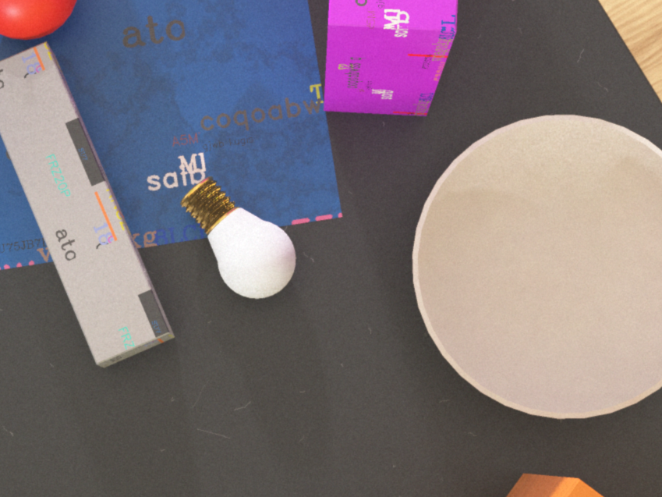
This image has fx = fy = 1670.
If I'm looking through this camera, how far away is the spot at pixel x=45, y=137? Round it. 97 cm
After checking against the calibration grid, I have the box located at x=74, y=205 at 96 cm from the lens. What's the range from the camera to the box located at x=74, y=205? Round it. 96 cm
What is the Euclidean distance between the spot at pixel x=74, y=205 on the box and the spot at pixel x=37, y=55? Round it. 9 cm
